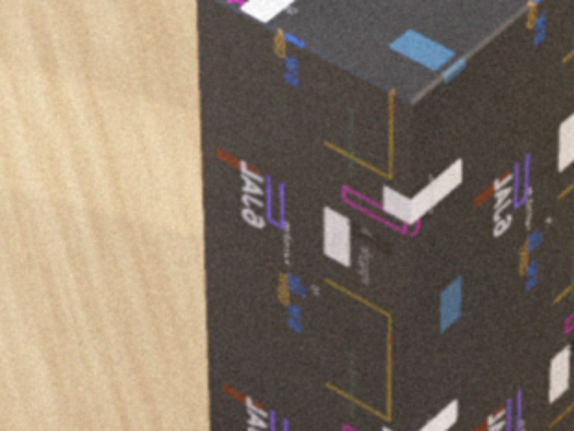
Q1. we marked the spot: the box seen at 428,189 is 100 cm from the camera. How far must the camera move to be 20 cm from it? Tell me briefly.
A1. That comes to 80 cm.

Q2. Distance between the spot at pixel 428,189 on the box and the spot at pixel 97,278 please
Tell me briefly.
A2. Straight line: 19.2 cm.

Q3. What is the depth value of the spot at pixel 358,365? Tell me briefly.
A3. It's 104.2 cm away.

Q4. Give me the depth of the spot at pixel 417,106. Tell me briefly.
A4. The camera is 98 cm from the spot at pixel 417,106.

